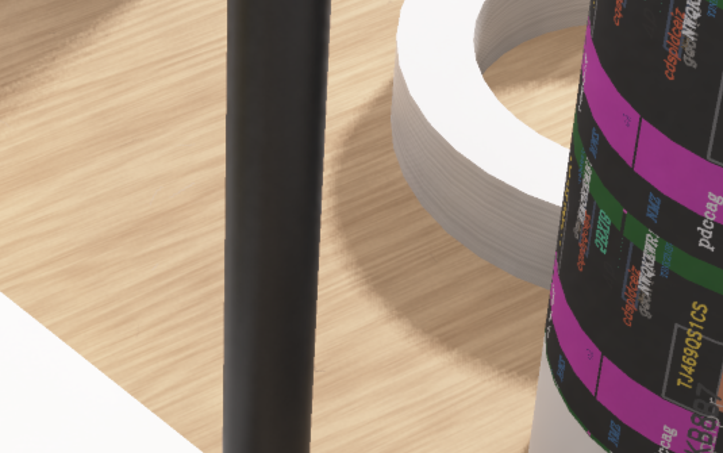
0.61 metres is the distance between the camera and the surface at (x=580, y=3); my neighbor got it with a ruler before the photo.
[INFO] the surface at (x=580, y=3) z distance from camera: 0.61 metres
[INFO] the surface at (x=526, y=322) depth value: 0.541 metres
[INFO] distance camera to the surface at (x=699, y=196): 0.403 metres
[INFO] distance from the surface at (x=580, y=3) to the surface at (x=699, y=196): 0.213 metres
